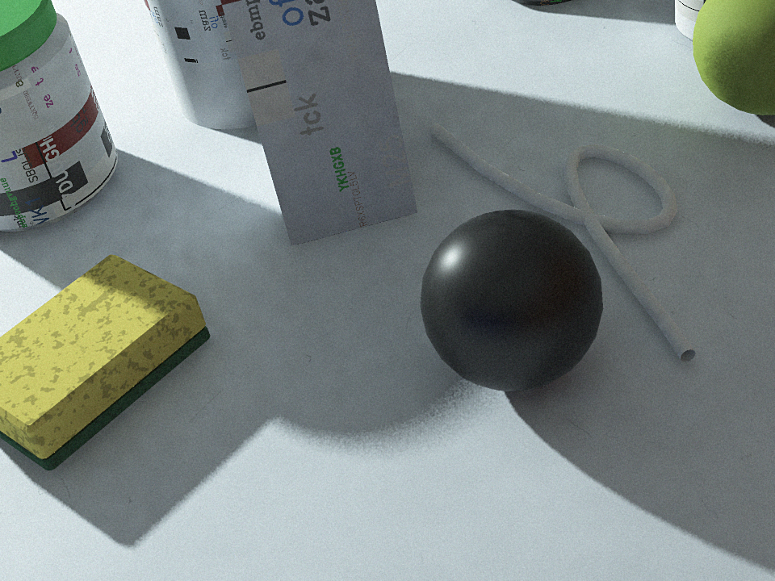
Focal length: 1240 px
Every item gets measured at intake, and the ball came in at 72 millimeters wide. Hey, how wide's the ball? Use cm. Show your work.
True size = 7.2 cm (given)
So the width is 7.2 cm.
